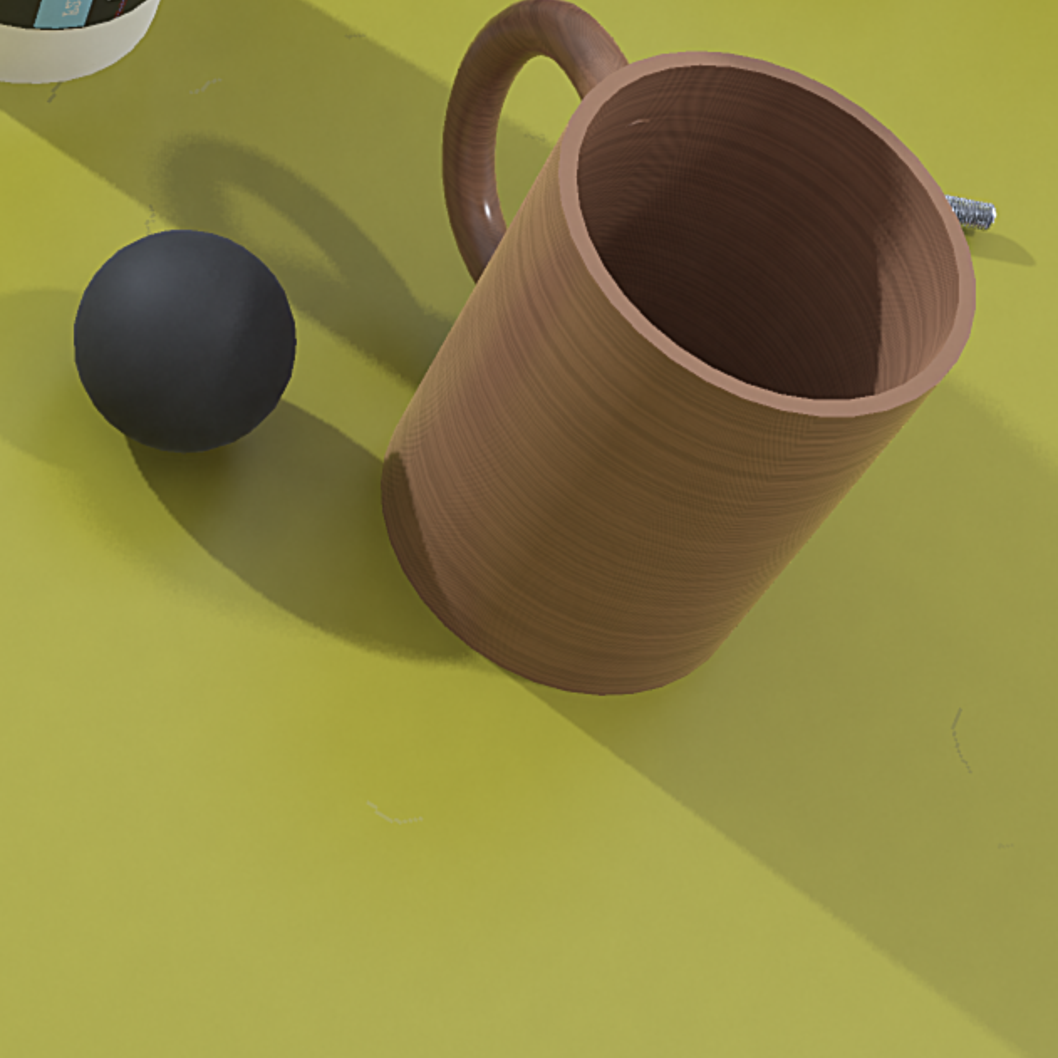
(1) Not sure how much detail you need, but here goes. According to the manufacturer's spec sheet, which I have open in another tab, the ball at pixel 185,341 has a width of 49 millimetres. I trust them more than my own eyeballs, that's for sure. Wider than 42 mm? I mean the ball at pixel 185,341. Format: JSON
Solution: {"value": true}
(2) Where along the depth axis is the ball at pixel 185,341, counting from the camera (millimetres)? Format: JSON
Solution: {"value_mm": 590}
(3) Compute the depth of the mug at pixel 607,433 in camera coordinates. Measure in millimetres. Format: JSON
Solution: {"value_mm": 559}
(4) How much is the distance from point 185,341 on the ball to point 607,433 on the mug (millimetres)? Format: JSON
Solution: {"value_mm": 98}
